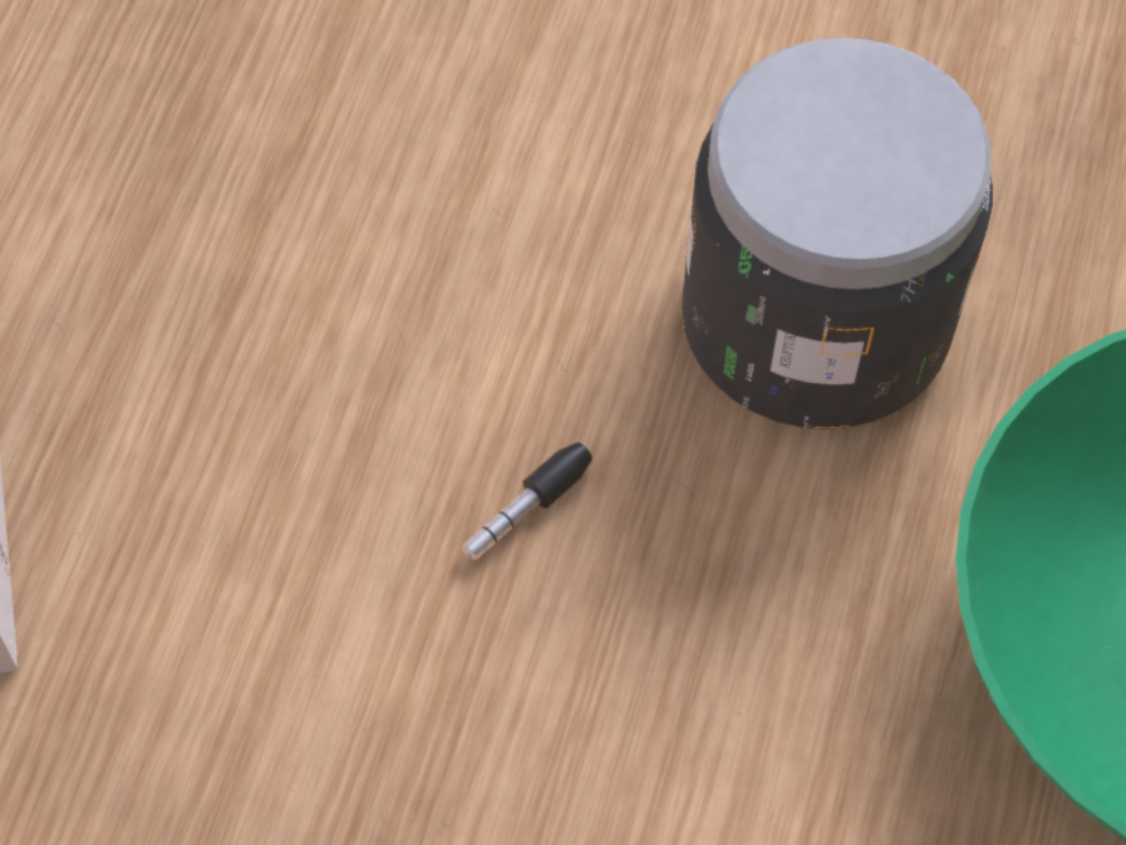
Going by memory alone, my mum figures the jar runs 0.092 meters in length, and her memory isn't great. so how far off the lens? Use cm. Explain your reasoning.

True span ≈ 12.3 cm
Edges: (772, 418), (889, 44)
Span in the image = √((889 - 772)² + (418 - 44)²) = 392 px
Focal length ≈ 2310 px
Distance from the camera = focal length · true span / span in the image = 2310 · 12.3 / 392 = 72.5 cm
